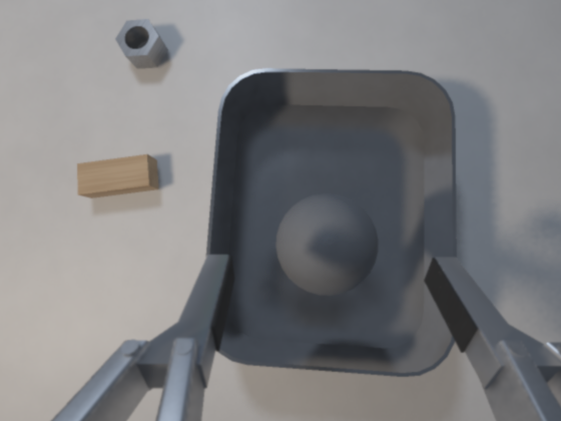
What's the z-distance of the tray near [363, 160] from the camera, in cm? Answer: 23.3 cm
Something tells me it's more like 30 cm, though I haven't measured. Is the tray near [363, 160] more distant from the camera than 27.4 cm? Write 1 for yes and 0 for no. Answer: 0
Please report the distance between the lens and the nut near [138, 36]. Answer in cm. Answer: 26.4 cm
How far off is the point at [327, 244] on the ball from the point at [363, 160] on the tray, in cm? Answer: 10.1 cm
